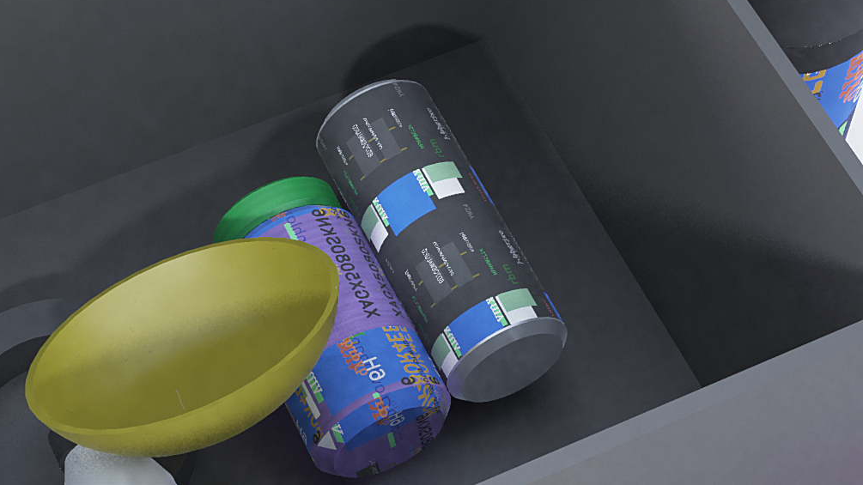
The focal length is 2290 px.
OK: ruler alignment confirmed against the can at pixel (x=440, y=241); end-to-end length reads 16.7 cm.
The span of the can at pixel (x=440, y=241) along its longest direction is 16.7 cm.
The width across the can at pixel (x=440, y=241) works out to 6.2 cm.
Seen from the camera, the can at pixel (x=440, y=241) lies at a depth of 108.6 cm.
